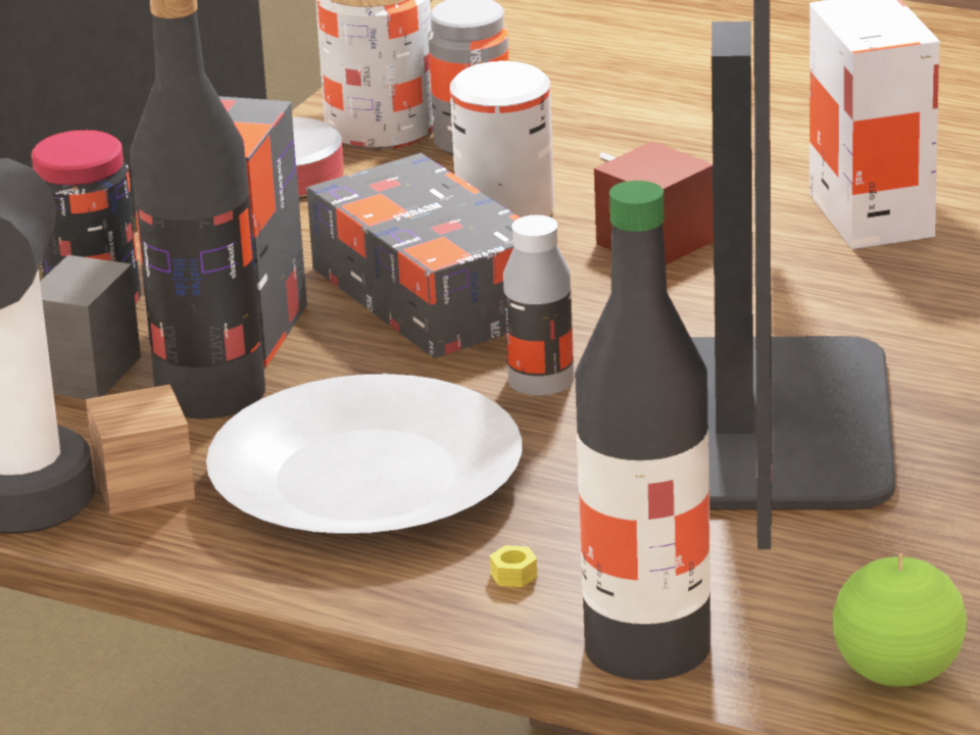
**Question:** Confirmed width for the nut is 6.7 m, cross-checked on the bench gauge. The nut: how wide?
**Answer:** About 0.03 m, going by the photo. Is 6.7 m a typo?

